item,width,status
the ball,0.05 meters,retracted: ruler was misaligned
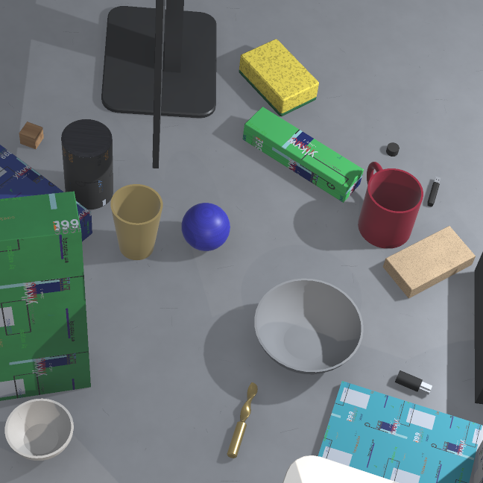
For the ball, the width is 0.06 meters.
